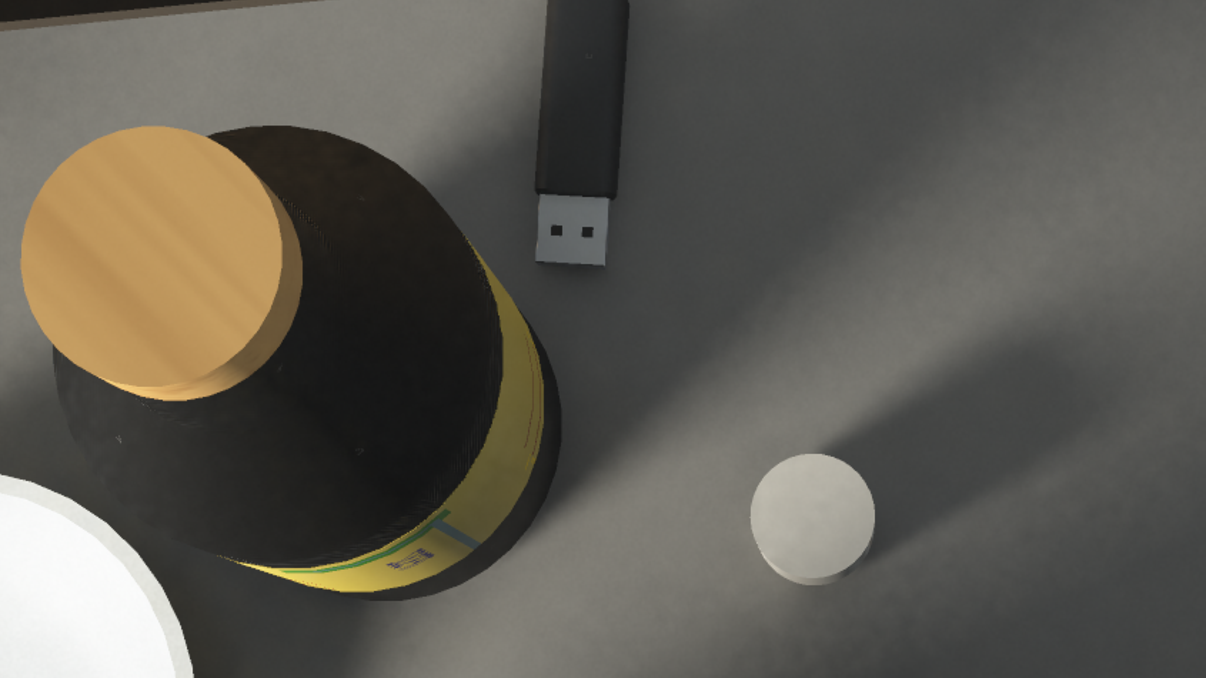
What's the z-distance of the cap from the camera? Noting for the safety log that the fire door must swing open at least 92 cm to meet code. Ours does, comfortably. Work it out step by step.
Real size ≈ 2.0 cm
Edge pixels: (751, 519), (874, 519)
Size in pixels = 874 - 751 = 123 px
Focal length ≈ 4020 px
Distance = focal length × real size / size in pixels = 4020 × 2.0 / 123 = 65.4 cm
